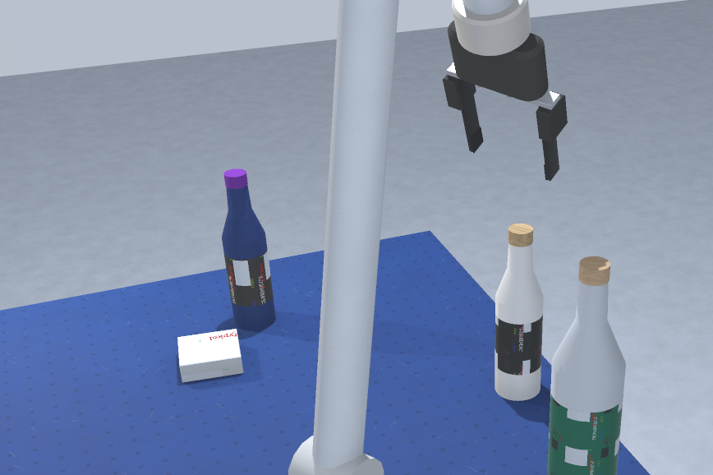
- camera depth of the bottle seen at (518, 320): 1.23 m
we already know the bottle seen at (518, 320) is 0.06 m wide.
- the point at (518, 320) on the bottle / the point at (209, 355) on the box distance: 0.44 m
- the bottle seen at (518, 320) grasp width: 0.06 m
